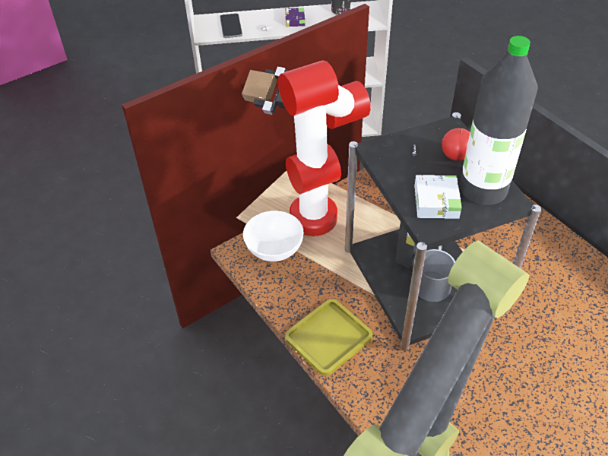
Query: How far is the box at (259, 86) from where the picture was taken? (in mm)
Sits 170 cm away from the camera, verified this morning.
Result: 1700
